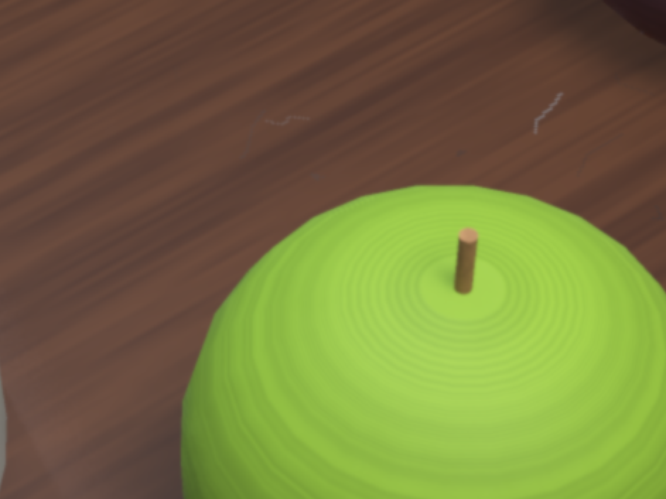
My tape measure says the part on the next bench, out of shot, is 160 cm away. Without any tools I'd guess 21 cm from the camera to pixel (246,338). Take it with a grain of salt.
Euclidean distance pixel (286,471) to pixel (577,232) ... 5 cm
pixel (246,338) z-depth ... 29 cm
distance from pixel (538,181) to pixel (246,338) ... 12 cm
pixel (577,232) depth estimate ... 30 cm
